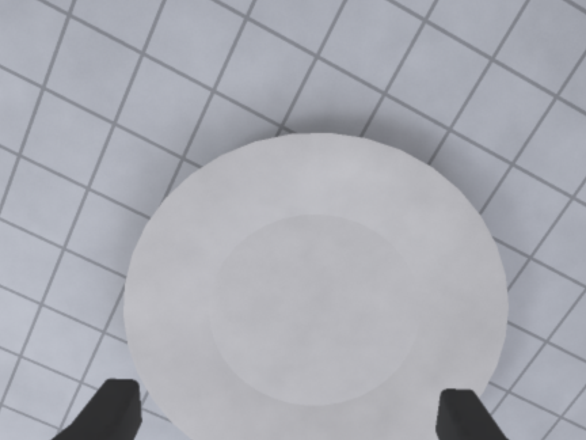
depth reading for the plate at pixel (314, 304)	31.4 cm
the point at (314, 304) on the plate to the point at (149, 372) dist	11.3 cm
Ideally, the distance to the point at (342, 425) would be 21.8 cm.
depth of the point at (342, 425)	33.3 cm
